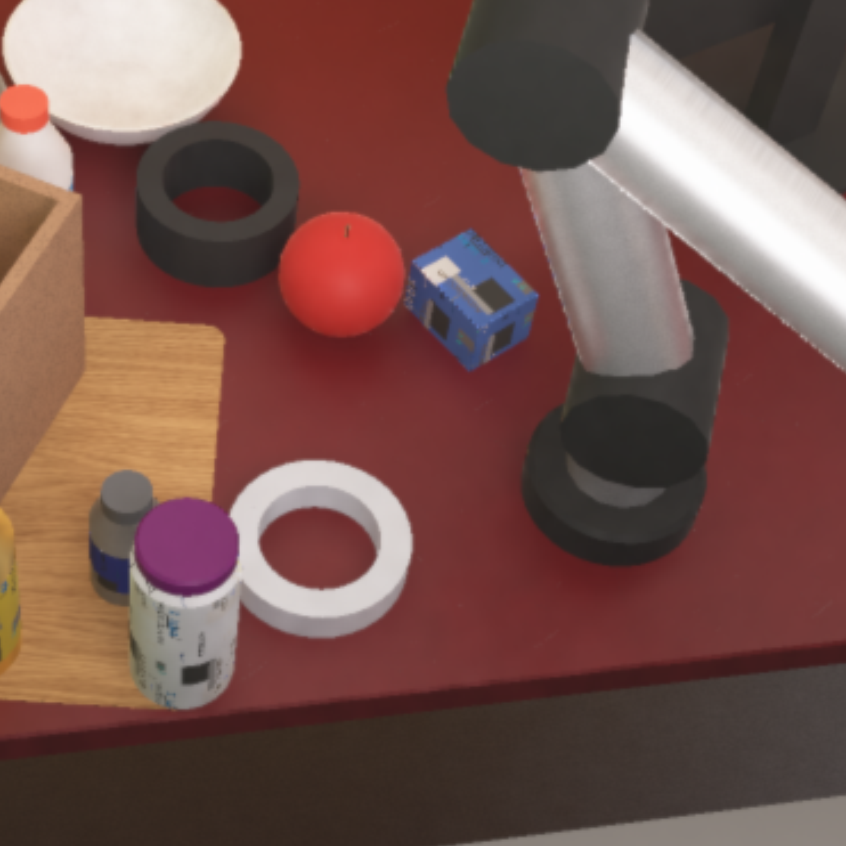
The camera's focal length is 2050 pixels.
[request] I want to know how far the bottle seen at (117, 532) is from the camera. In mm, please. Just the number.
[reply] 1181
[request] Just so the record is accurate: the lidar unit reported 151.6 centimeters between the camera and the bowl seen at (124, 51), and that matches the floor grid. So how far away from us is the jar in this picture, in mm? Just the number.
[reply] 1100
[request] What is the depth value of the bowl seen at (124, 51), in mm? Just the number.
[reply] 1516
